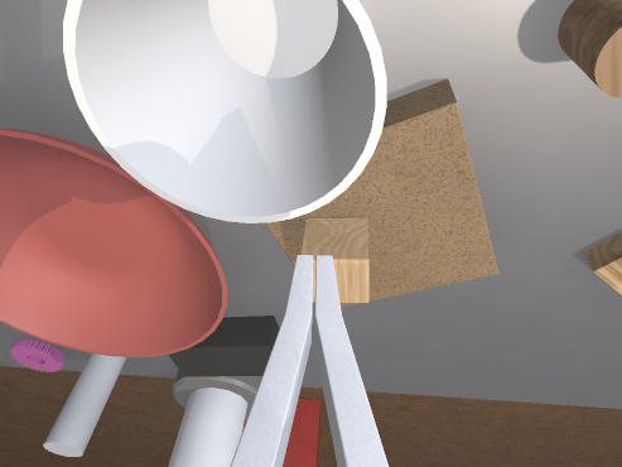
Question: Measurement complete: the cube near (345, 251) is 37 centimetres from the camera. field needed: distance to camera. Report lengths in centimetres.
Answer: 37 centimetres

